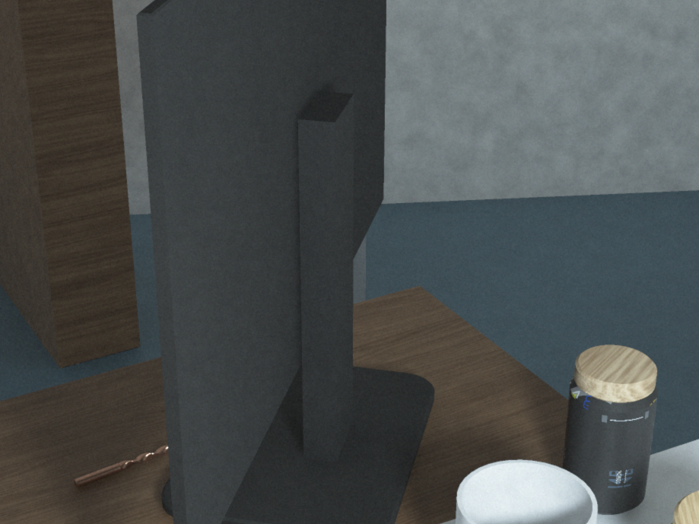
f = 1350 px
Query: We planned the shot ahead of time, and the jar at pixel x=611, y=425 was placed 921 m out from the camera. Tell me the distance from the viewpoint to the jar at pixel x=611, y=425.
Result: 921 m can't be right. It looks like about 921 mm.
